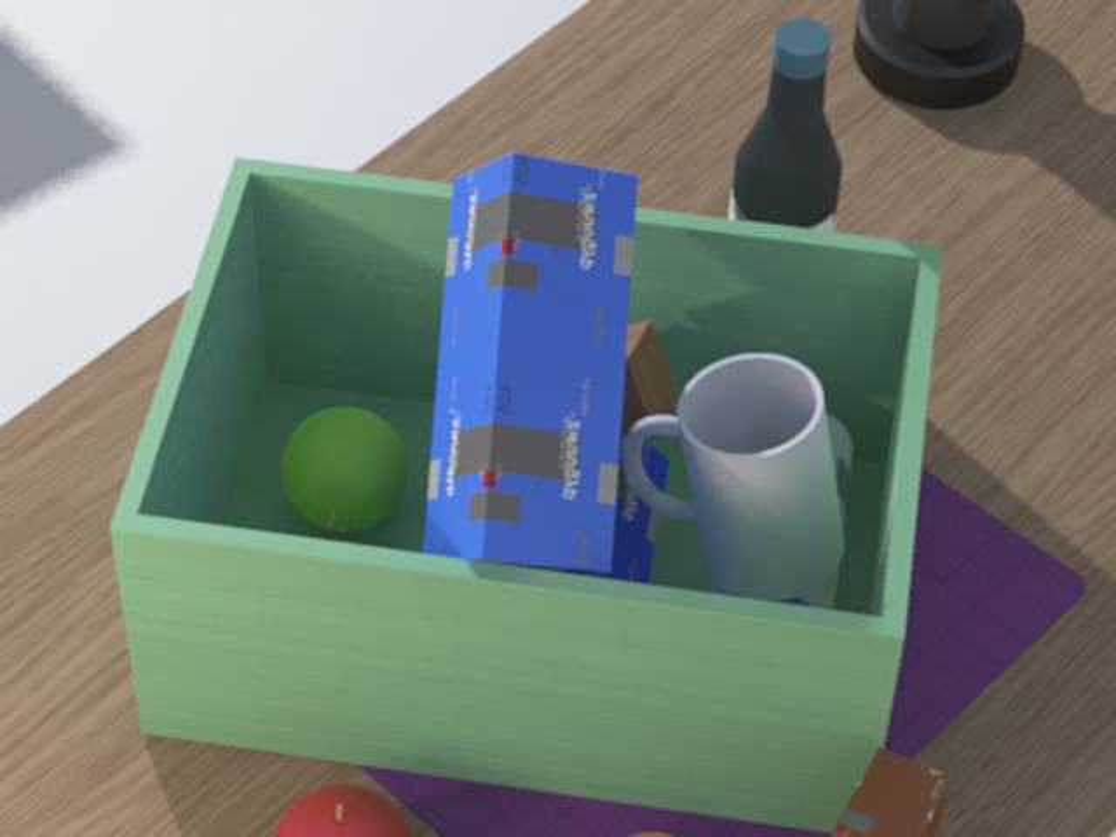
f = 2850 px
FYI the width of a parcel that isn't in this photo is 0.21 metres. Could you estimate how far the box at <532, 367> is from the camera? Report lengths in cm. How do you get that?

True size ≈ 9.4 cm
Edge pixels: (441, 355), (623, 370)
Apparent size = √((623 - 441)² + (370 - 355)²) = 183 px
Depth = focal length × true size / apparent size = 2850 × 9.4 / 183 = 146.4 cm
